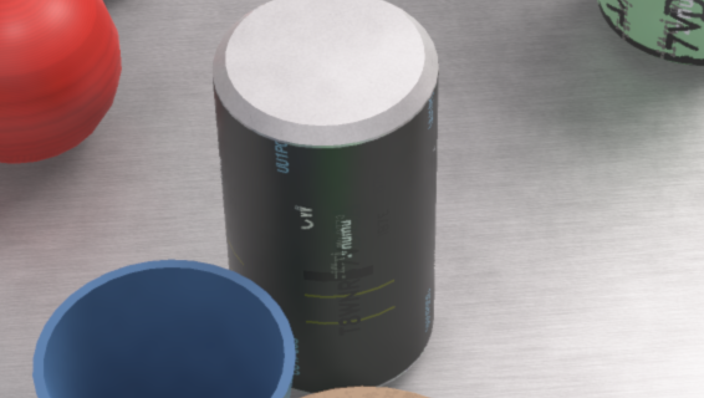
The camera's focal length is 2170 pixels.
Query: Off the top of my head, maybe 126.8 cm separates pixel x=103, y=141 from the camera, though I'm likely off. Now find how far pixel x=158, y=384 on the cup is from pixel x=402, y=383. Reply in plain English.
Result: Measured point to point, pixel x=158, y=384 on the cup and pixel x=402, y=383 are 9 cm apart.
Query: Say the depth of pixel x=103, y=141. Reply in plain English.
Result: Pixel x=103, y=141 sits 78.2 cm from the camera.
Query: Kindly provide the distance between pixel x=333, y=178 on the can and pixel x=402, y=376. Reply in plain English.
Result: The 3D distance between pixel x=333, y=178 on the can and pixel x=402, y=376 comes to 10.7 cm.
